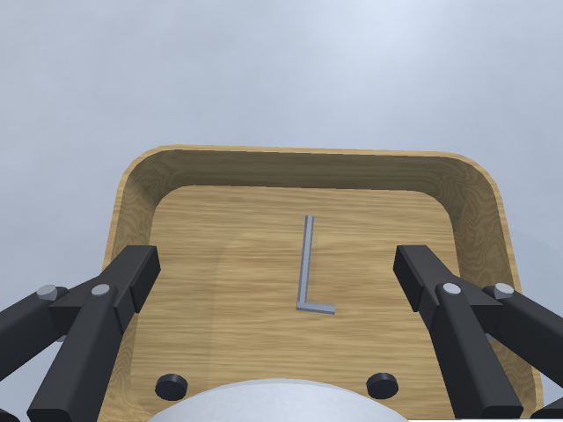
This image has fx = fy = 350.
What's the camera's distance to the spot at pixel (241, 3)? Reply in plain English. Its depth is about 325 mm.
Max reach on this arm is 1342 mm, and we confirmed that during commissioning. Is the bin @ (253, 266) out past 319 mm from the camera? no
